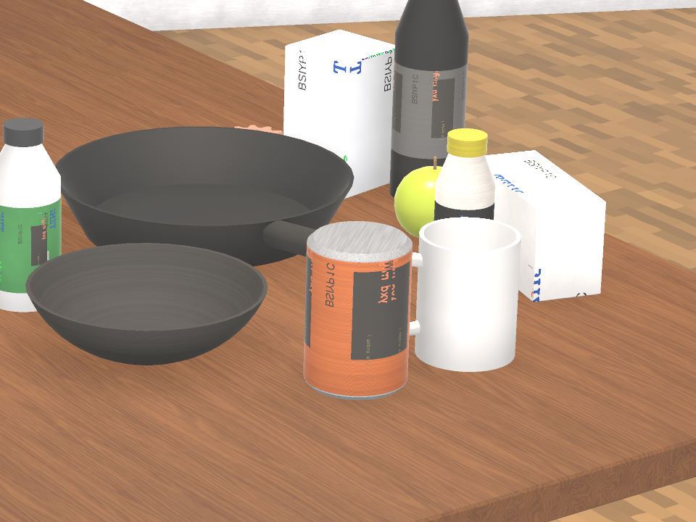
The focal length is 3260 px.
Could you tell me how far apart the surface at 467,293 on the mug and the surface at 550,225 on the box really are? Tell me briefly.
Roughly 0.16 metres in a straight line.
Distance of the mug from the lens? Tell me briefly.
Around 2.32 metres.
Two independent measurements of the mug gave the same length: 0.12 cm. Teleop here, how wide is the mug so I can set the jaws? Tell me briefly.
Around 0.07 metres across.
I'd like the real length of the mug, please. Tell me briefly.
I think there's been a mix-up: it looks like 0.12 metres, not 0.12 cm.
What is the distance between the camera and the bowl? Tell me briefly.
I'd estimate 2.43 metres.
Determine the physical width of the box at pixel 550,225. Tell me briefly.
Close to 0.07 metres.
